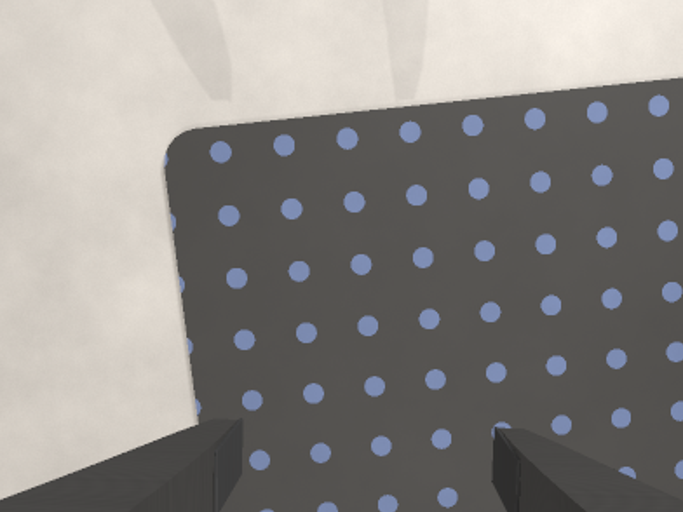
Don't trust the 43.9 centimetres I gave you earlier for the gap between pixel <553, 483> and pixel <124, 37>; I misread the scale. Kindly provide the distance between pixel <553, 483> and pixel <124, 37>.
25.8 centimetres

